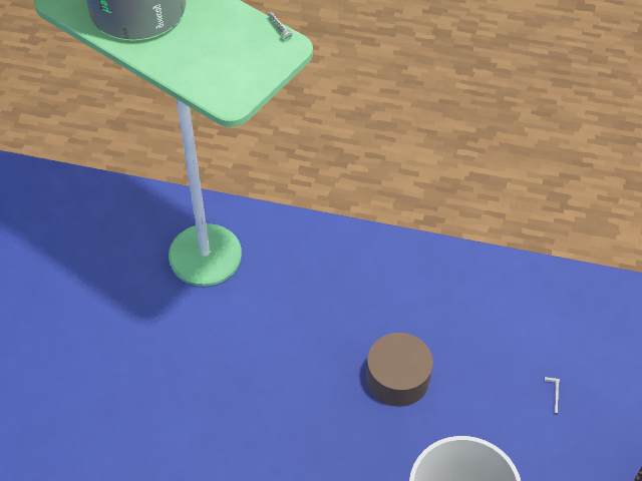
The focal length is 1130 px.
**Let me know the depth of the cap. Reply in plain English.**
Around 908 mm.

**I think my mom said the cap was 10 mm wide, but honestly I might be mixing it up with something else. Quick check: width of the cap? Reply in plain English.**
It measures about 50 mm.

